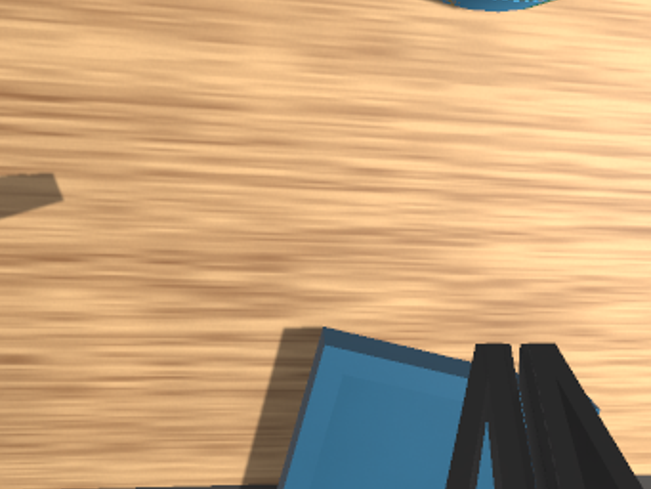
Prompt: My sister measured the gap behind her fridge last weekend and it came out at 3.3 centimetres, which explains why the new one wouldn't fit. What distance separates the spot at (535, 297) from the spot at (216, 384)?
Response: 9.4 centimetres.

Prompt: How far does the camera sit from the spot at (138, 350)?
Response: 20.9 centimetres.

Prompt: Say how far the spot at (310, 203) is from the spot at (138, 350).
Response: 6.1 centimetres.

